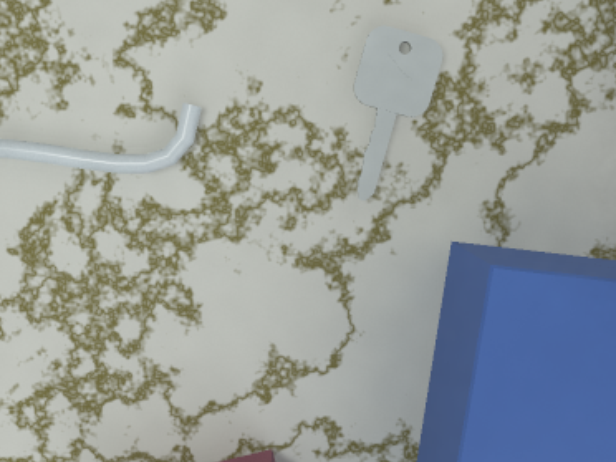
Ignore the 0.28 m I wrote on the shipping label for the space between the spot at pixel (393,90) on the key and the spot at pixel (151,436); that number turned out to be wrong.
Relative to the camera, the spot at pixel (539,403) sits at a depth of 0.203 m.
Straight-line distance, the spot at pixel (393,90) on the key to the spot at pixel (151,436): 0.146 m.
